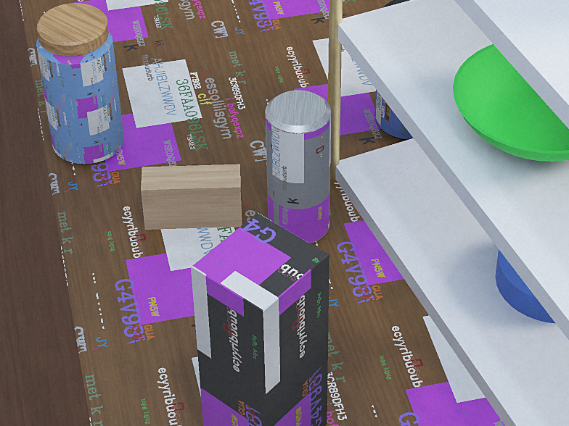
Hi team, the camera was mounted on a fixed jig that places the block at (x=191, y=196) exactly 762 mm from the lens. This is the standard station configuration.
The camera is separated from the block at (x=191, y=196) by 762 mm.
